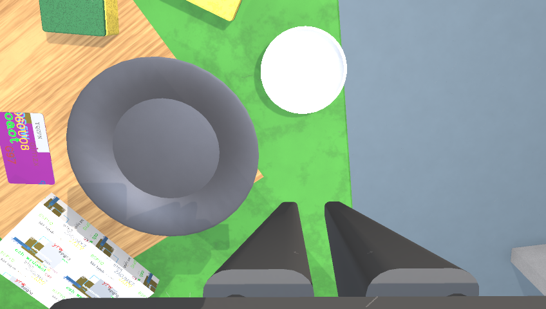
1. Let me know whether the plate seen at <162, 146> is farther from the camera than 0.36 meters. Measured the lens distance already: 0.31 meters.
No.
